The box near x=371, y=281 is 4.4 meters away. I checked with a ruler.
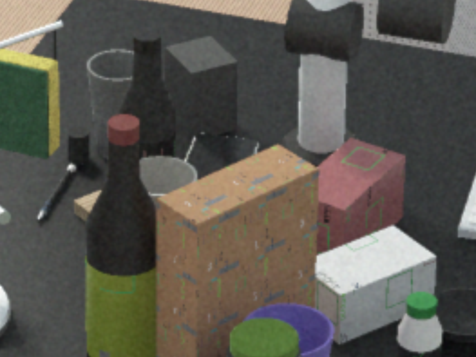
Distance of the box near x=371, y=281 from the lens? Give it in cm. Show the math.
Distance ≈ 440.0 cm (from the question)
There's nothing to calculate: the depth is 440.0 cm.
